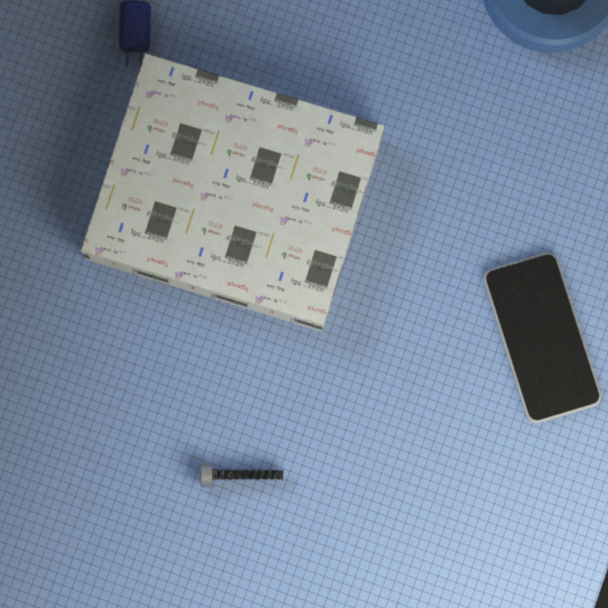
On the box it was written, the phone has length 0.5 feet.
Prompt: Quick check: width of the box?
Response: 0.8 feet

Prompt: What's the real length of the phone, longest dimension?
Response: According to the information above, 0.5 feet.

